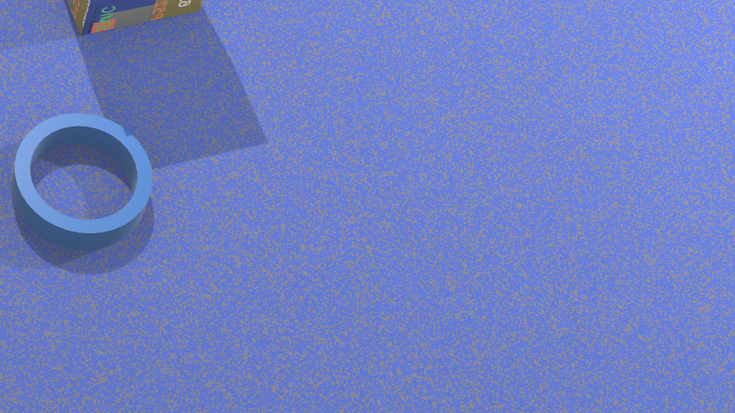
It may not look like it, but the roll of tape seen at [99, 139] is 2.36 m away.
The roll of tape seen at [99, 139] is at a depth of 2.36 m.
